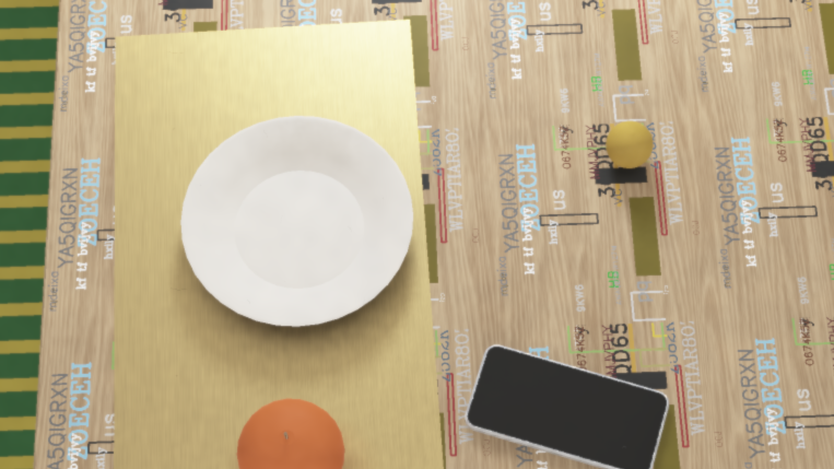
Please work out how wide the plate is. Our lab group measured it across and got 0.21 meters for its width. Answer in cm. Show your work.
Physical size = 21.0 cm (given)
Answer: 21.0 cm
